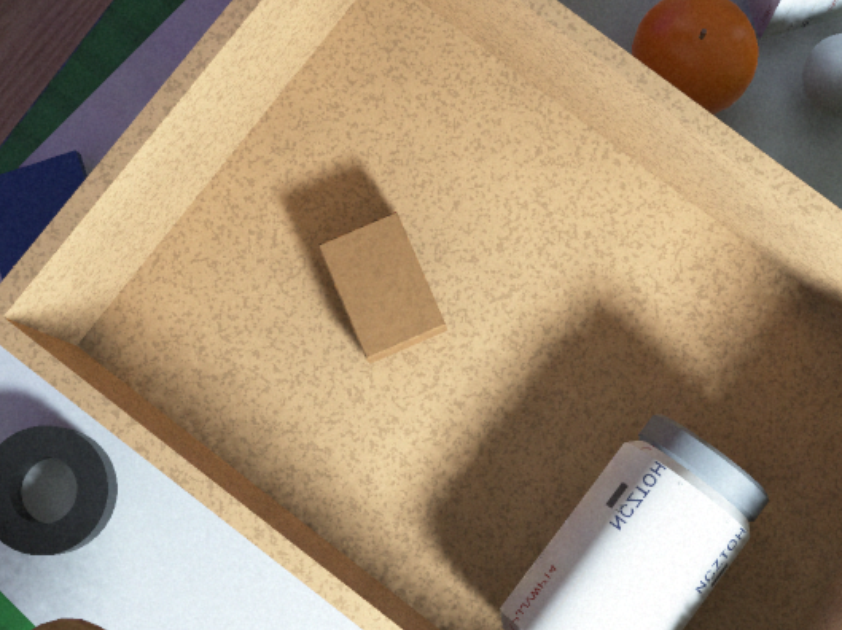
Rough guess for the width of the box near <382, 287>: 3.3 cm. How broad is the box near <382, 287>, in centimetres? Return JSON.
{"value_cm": 4.2}
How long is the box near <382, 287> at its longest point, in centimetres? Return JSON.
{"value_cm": 6.2}
